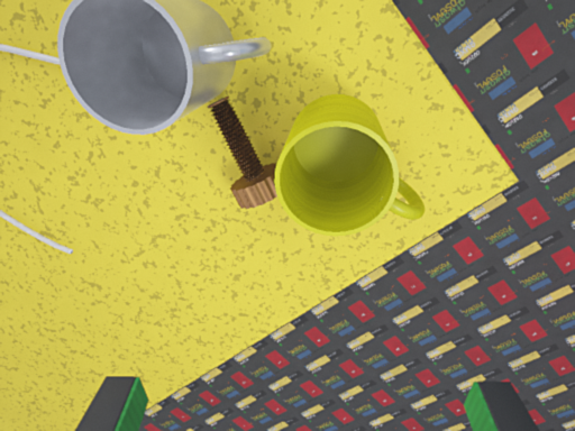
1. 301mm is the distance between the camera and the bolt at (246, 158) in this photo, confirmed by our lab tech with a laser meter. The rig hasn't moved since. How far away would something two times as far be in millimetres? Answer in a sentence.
That comes to 602mm.
